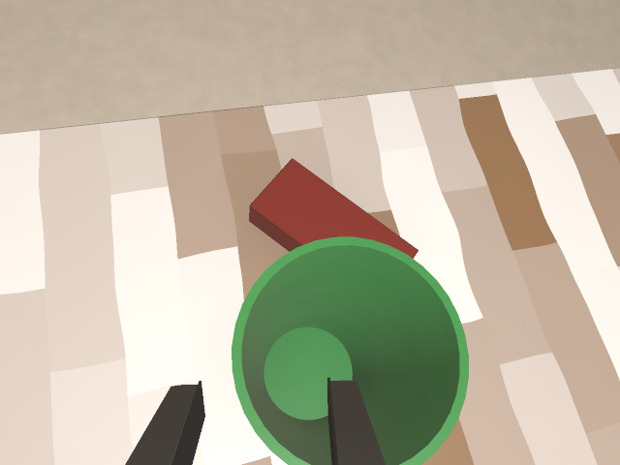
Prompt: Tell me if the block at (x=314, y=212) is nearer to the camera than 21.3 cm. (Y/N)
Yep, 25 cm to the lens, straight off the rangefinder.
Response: N.

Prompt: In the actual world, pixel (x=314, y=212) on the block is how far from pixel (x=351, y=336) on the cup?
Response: 6.7 cm.

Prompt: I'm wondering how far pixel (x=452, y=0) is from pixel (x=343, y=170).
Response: 145.3 cm.

